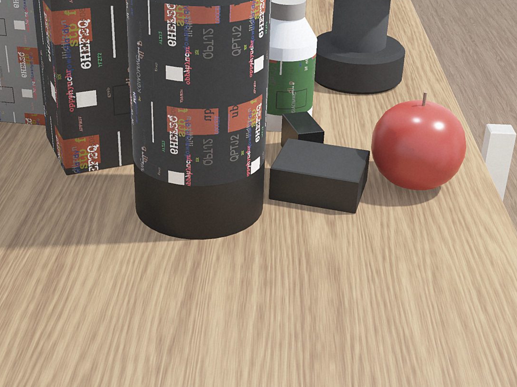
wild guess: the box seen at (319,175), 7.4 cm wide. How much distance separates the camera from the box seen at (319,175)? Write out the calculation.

Physical size ≈ 6.8 cm
Endpoints: (270, 166), (365, 182)
Apparent size = √((365 − 270)² + (182 − 166)²) = 96 px
Focal length ≈ 820 px
Distance = focal length × physical size / apparent size = 820 × 6.8 / 96 = 58.1 cm
